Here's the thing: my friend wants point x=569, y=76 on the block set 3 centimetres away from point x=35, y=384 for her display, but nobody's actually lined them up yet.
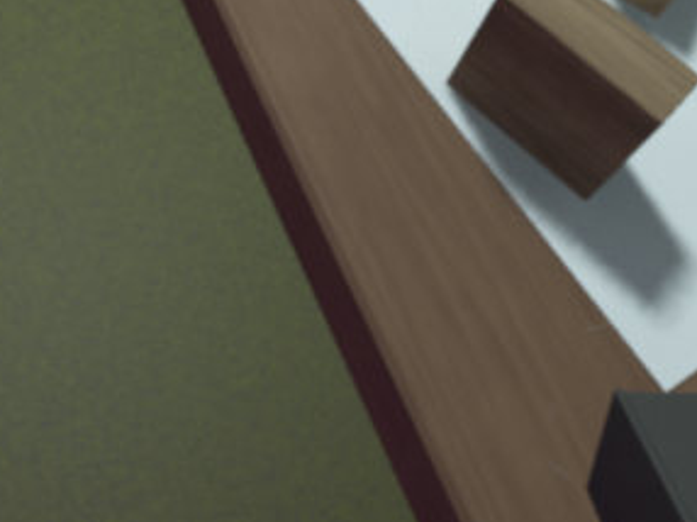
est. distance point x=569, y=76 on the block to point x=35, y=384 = 85.3 centimetres.
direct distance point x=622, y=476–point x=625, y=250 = 18.5 centimetres.
